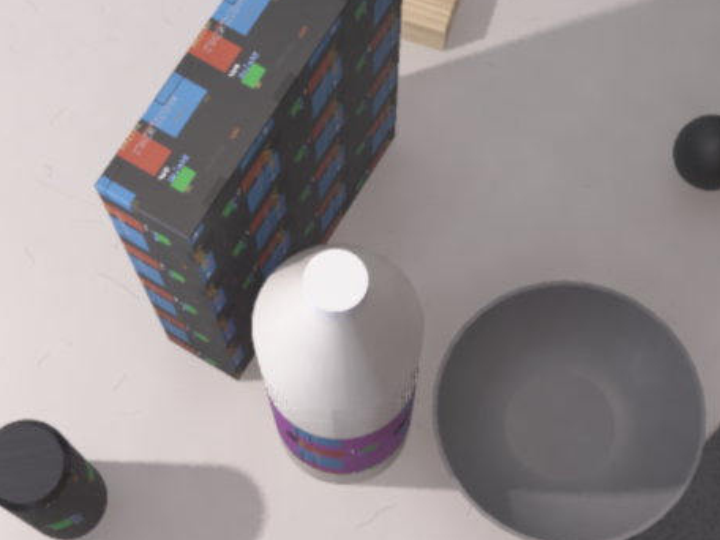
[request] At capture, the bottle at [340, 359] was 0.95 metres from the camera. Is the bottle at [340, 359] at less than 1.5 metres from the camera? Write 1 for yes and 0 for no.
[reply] 1
